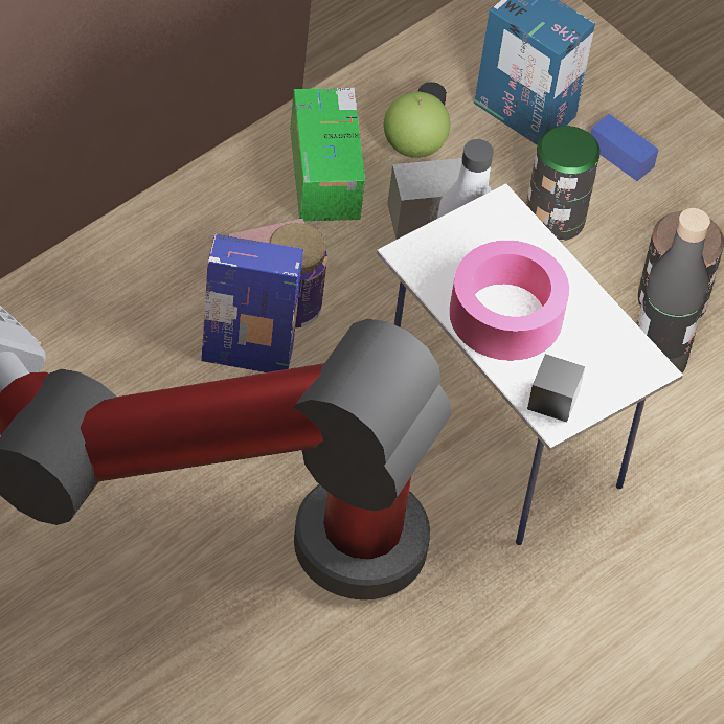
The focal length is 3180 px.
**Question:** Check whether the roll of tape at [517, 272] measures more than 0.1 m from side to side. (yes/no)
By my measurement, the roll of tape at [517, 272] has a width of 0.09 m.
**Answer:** No.

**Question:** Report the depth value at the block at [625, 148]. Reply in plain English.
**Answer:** That's 2.82 m.

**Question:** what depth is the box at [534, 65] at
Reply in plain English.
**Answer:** That's 2.79 m.

